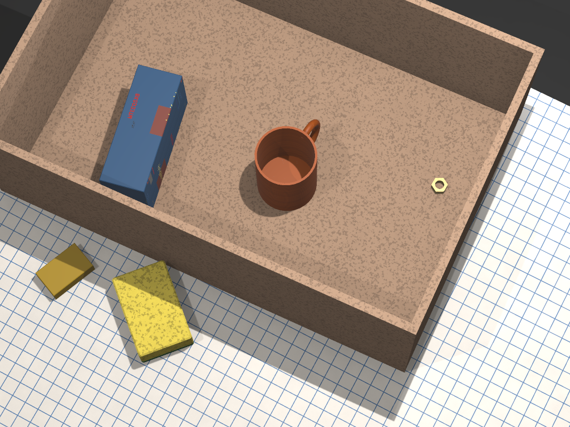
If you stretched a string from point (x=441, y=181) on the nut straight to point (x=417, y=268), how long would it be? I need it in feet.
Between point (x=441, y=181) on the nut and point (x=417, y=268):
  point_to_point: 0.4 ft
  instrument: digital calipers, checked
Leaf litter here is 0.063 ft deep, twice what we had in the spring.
0.4 ft.
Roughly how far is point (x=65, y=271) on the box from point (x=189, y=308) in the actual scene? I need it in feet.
0.5 ft.
